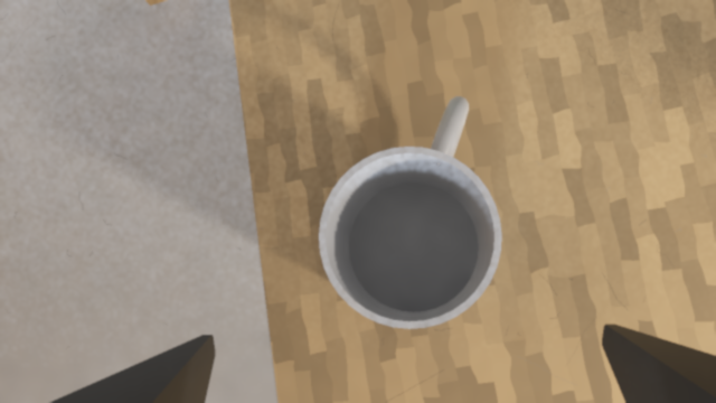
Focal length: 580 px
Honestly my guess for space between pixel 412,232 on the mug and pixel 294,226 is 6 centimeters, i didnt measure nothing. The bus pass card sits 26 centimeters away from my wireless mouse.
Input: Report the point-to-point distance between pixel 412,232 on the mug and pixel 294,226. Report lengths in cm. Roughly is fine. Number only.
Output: 7
